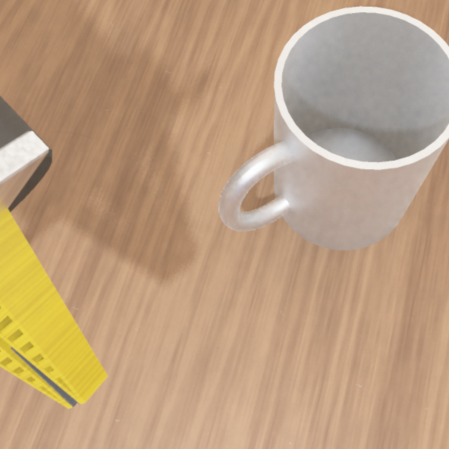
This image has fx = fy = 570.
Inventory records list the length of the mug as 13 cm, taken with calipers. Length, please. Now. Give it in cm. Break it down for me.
Actual size = 13.0 cm (as stated)
Answer: 13.0 cm
